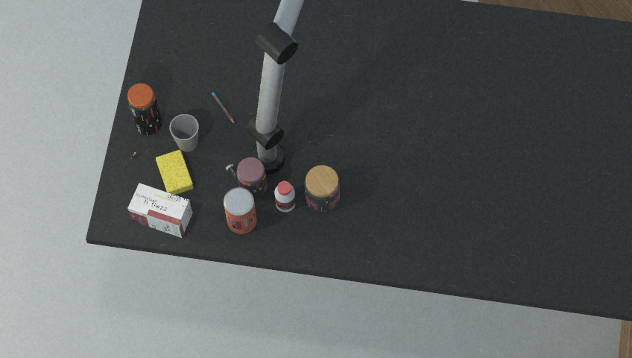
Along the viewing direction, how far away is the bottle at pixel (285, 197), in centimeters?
around 300 centimeters
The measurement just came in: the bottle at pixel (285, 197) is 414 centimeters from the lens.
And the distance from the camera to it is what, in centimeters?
414 centimeters
